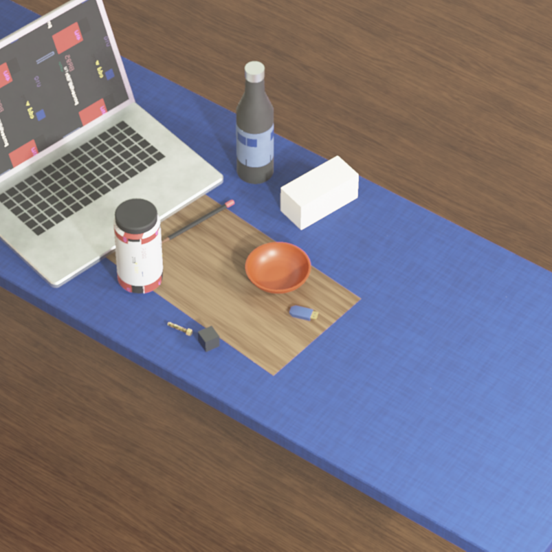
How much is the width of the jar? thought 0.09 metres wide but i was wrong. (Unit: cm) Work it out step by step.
Depth ≈ 325.3 cm
Edge pixels: (115, 247), (160, 244)
Size in the image = √((160 − 115)² + (247 − 244)²) = 45 px
Focal length ≈ 2140 px
Real size = depth × size in the image / focal length = 325.3 × 45 / 2140 = 6.8 cm
